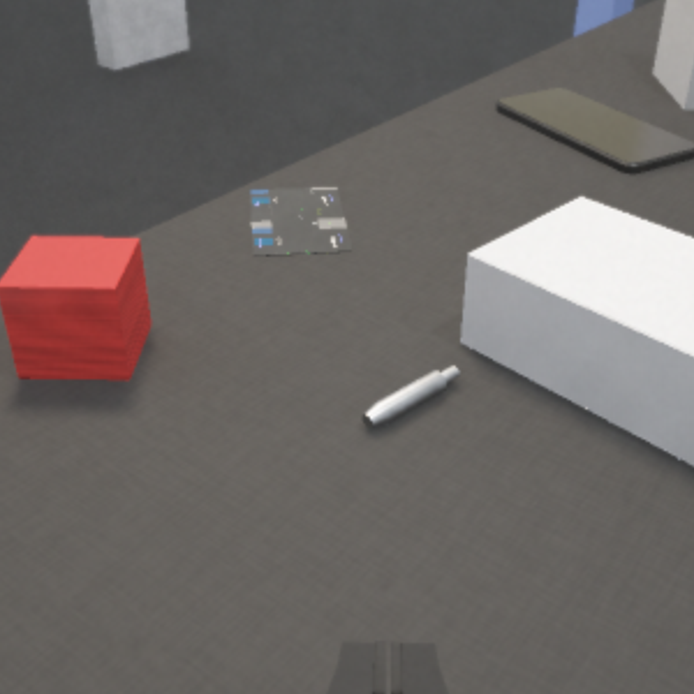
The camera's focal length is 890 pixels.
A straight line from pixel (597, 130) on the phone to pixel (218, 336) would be 34.9 centimetres long.
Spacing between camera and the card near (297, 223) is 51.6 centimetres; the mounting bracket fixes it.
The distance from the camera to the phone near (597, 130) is 62.5 centimetres.
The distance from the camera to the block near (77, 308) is 37.1 centimetres.
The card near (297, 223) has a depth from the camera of 51.6 centimetres.
